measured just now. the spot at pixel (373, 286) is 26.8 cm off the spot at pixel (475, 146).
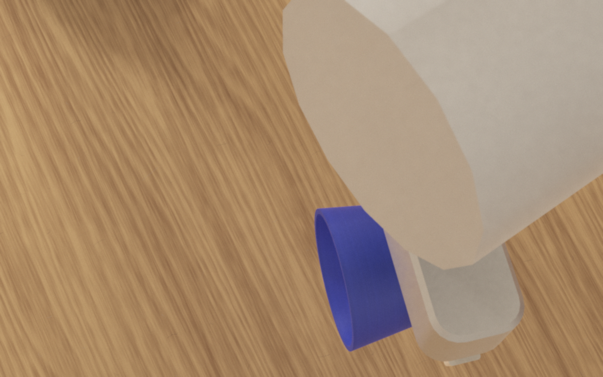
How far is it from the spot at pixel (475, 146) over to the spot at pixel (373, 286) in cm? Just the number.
26.8
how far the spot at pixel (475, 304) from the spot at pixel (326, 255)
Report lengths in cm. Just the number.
17.2
